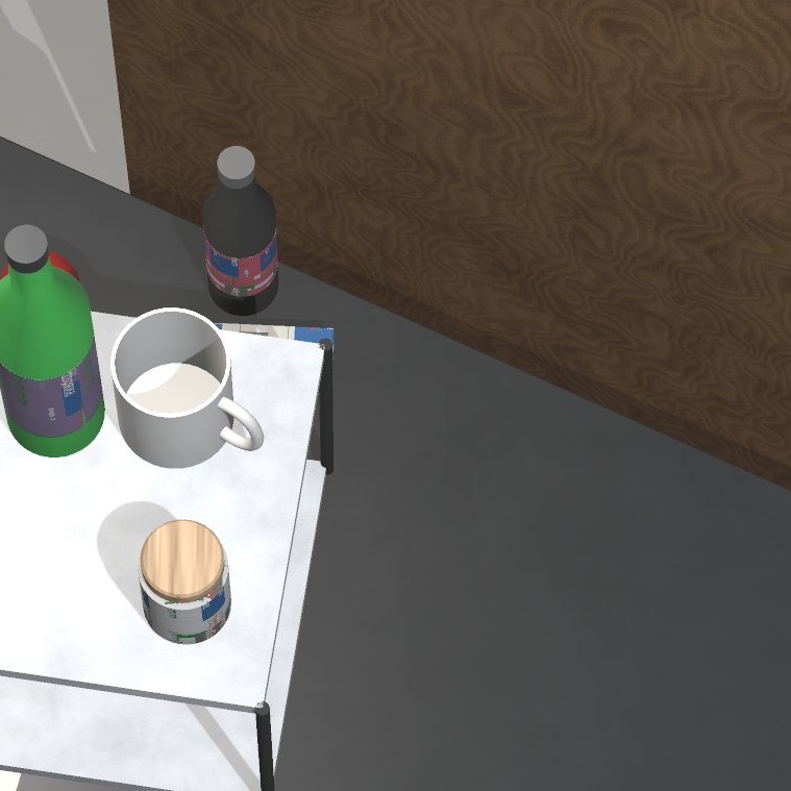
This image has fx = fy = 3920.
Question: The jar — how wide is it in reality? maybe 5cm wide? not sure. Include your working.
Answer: Distance ≈ 286.1 cm
Edge pixels: (139, 587), (228, 577)
Apparent size = sqrt((228 - 139)^2 + (587 - 577)^2) = 90 px
True size = distance * apparent size / focal length = 286.1 * 90 / 3920 = 6.6 cm
